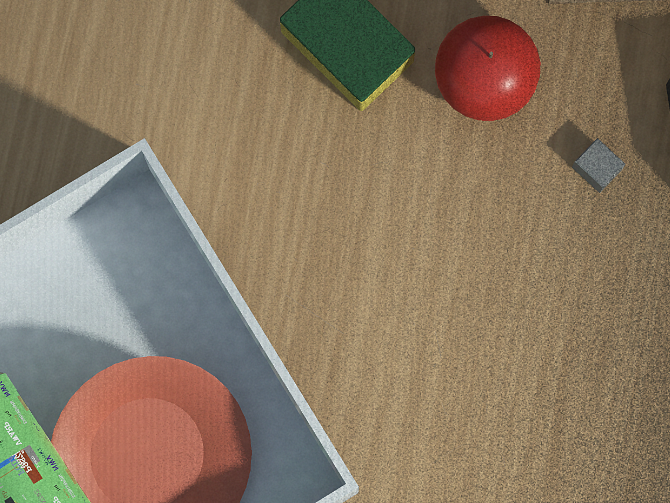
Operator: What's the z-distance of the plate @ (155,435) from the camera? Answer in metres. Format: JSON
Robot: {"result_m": 1.75}
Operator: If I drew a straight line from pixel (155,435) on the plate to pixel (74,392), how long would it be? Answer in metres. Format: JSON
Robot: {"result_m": 0.08}
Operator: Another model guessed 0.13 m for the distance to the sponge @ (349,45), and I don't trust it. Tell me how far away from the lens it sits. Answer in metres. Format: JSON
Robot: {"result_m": 1.79}
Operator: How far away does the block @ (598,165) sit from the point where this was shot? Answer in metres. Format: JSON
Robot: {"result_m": 1.79}
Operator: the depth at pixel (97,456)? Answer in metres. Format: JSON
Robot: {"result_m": 1.74}
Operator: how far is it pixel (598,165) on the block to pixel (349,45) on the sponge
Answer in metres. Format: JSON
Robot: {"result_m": 0.21}
